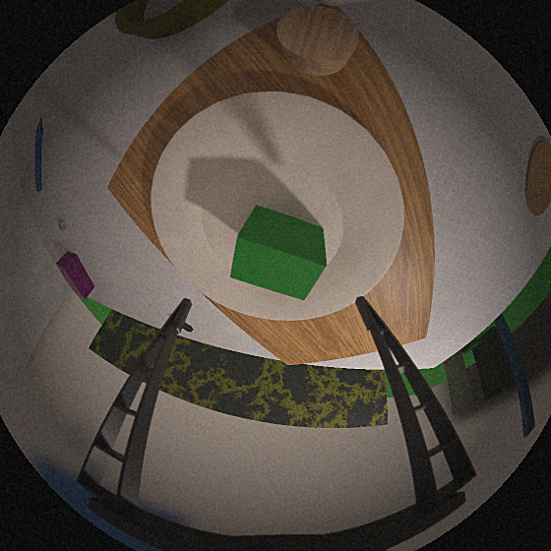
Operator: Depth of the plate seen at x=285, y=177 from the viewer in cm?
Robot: 11.9
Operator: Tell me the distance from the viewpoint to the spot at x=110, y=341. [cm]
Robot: 50.3
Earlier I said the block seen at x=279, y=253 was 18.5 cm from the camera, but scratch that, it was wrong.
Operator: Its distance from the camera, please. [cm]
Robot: 10.7
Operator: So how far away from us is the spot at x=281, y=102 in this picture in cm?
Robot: 7.6
